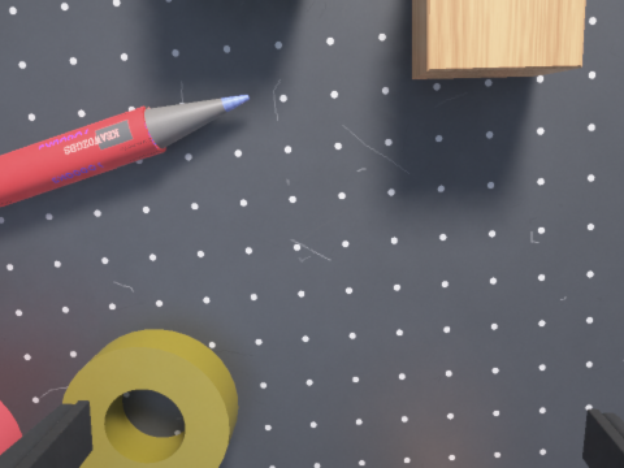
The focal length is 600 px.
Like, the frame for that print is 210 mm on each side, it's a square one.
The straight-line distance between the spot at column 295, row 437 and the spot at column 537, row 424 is 103 mm.
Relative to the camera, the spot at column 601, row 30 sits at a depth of 216 mm.
